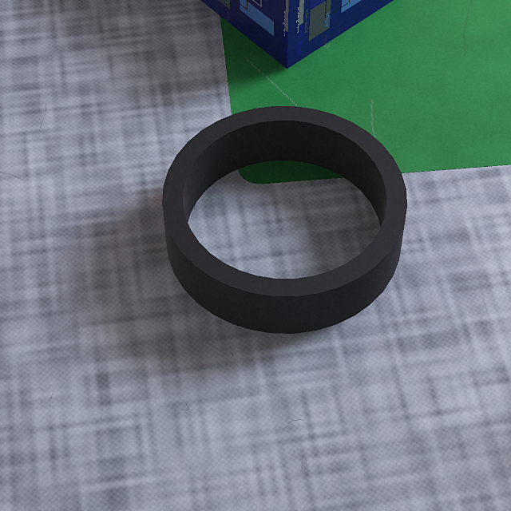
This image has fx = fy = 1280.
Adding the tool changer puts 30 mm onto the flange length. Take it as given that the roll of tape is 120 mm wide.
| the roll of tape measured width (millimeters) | 120 |
